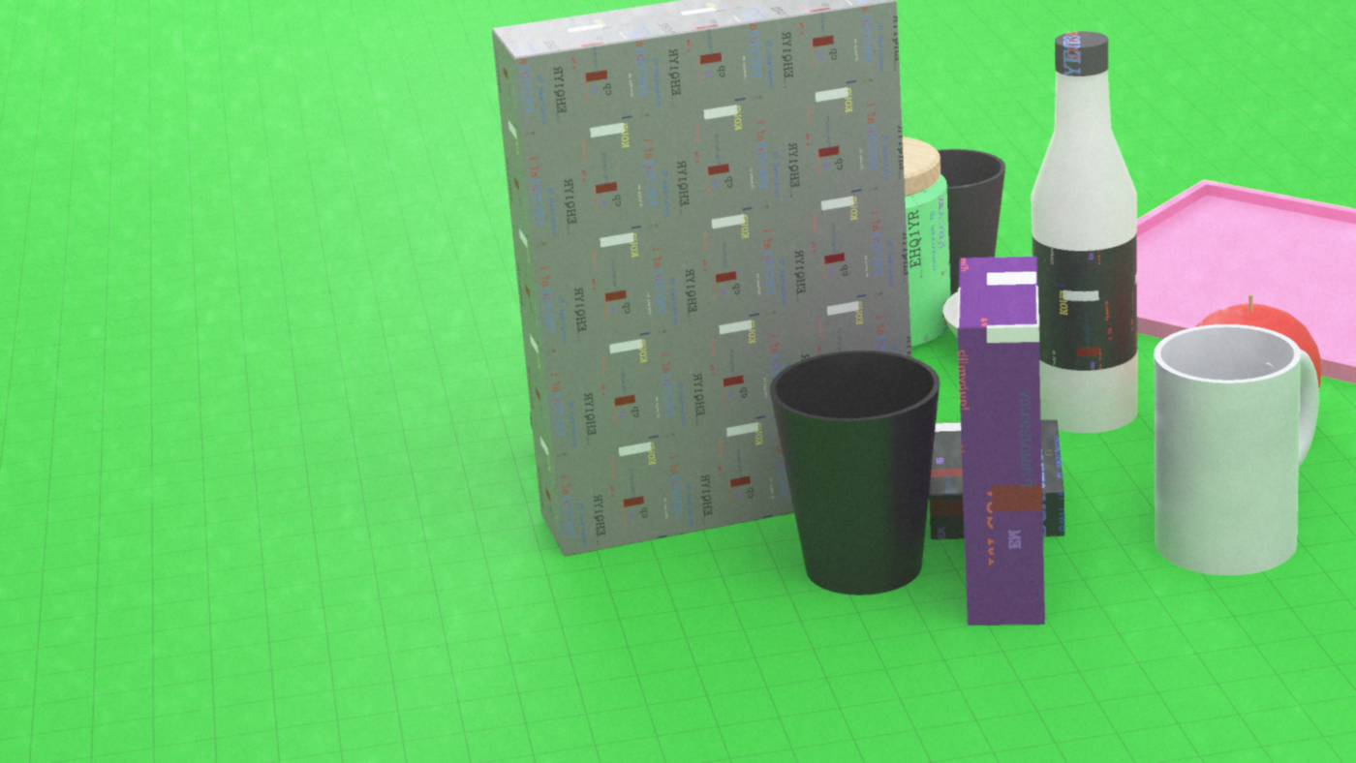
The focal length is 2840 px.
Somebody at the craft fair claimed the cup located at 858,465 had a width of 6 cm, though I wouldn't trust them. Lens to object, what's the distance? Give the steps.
Actual size ≈ 7.5 cm
Edge pixels: (786, 473), (930, 473)
Size in the image = 930 - 786 = 144 px
Distance from the camera = focal length · actual size / size in the image = 2840 · 7.5 / 144 = 147.9 cm
